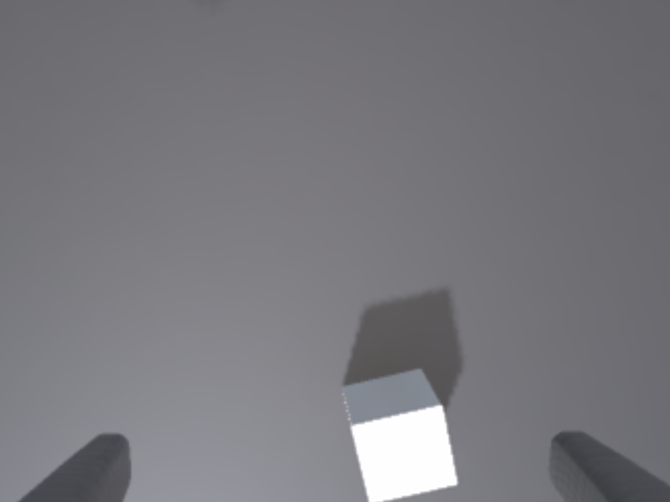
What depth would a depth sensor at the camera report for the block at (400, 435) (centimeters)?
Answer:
20.2 centimetres
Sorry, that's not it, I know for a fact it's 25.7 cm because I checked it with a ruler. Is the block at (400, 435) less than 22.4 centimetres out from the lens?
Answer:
nope
